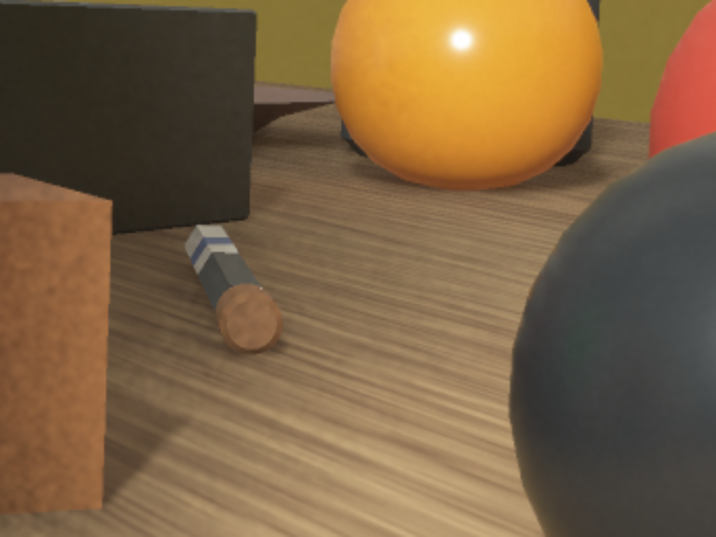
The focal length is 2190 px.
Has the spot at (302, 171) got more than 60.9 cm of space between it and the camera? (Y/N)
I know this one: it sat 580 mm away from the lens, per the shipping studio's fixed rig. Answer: N
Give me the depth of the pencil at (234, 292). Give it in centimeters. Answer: 27.3 cm
